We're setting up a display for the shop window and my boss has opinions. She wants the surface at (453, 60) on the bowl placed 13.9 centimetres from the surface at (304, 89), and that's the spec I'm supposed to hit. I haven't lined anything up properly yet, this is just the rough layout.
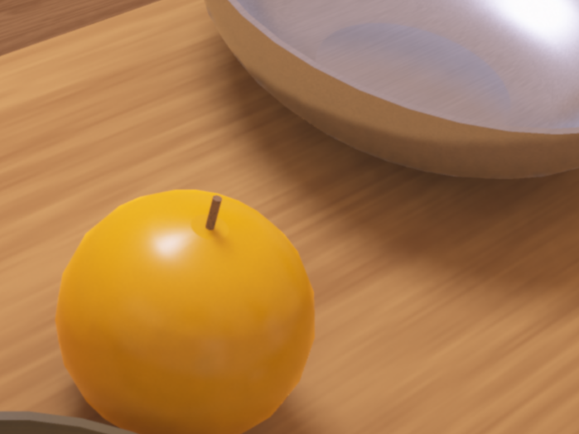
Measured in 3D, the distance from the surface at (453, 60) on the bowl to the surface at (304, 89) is 12.8 centimetres.
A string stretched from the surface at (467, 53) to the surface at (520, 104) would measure 3.6 centimetres.
